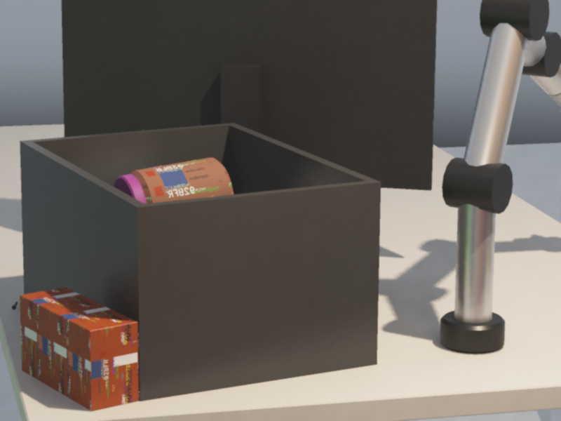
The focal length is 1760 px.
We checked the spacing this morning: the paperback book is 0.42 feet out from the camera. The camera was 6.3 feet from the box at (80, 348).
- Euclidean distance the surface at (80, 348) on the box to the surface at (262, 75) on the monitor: 2.2 feet
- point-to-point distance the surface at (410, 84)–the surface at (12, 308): 2.1 feet
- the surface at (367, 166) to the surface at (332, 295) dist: 1.6 feet
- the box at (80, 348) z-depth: 6.3 feet
